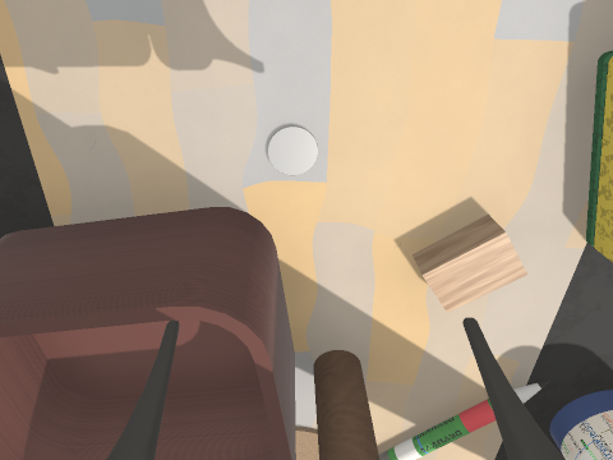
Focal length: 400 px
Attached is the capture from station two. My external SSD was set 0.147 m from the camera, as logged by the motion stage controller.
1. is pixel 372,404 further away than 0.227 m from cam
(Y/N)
Y.
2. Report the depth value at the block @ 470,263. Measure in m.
0.216 m, roughly.
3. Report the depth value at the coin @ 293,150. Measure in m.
0.201 m.
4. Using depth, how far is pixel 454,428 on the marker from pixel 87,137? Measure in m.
My estimate is 0.305 m.
